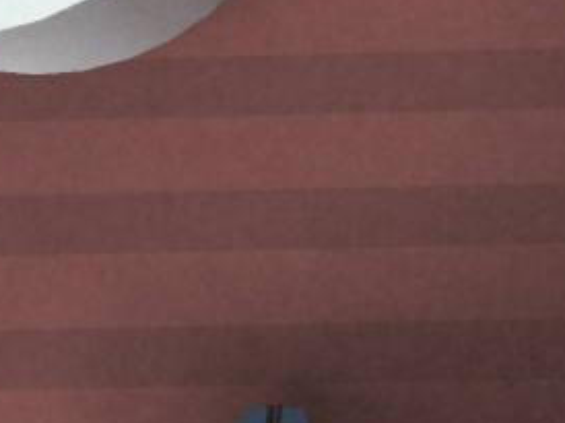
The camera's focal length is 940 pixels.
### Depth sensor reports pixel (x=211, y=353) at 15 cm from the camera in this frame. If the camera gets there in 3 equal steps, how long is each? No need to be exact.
5 cm

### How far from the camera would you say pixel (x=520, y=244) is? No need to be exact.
15 cm

